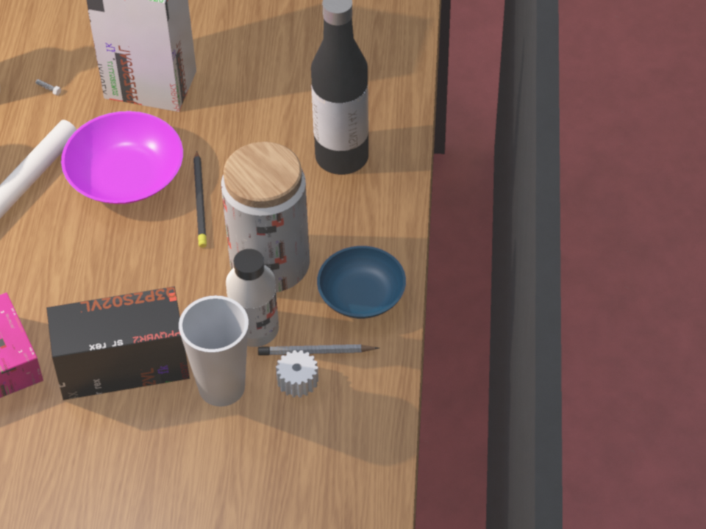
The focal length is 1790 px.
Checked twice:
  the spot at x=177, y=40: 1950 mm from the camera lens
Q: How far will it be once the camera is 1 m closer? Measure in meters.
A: 0.95 m
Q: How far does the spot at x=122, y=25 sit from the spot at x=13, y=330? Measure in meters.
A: 0.37 m
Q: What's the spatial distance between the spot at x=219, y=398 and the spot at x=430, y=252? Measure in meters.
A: 1.09 m
